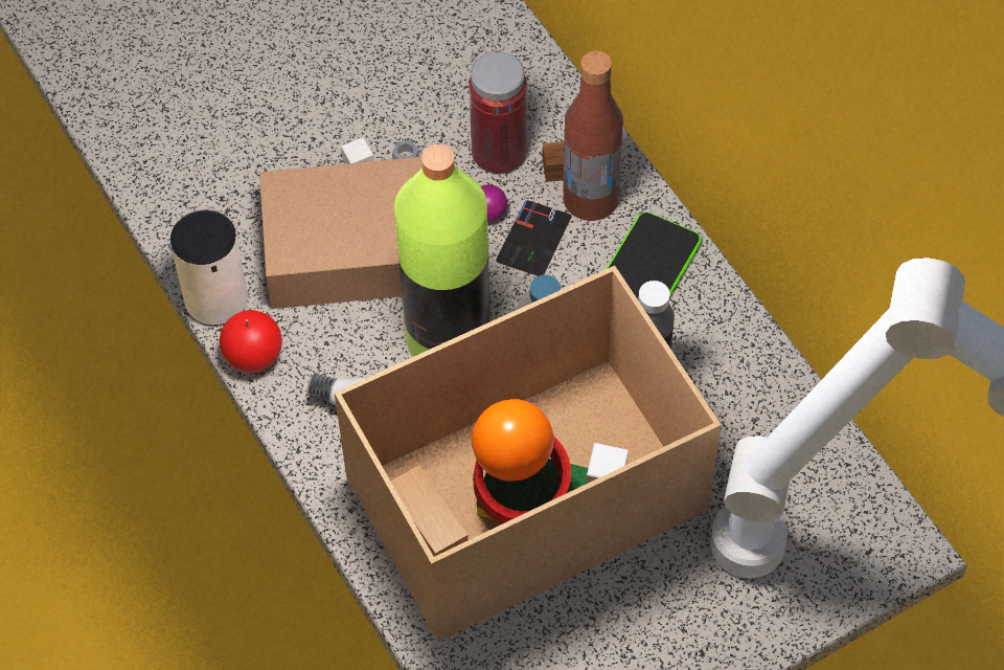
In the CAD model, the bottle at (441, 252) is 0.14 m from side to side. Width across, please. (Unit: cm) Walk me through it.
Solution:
Real size ≈ 14.0 cm (from the question)
No estimate is needed, so the answer is 14.0 cm.
